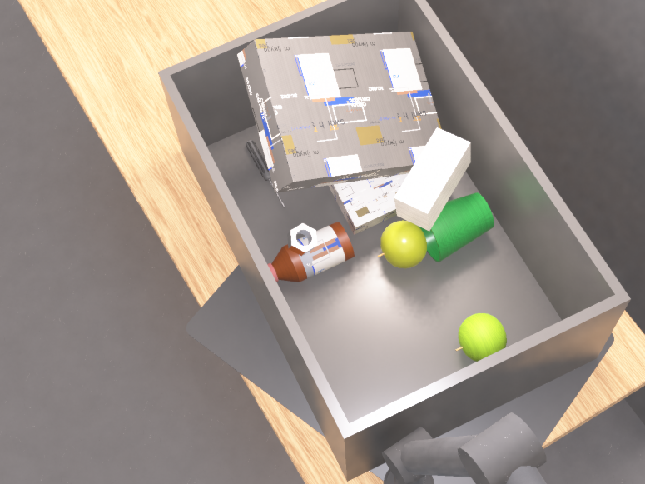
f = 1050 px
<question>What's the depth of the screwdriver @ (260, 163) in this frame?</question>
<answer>Estimated at 5.5ft.</answer>
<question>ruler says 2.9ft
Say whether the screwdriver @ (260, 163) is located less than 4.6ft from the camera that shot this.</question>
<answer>Yes</answer>
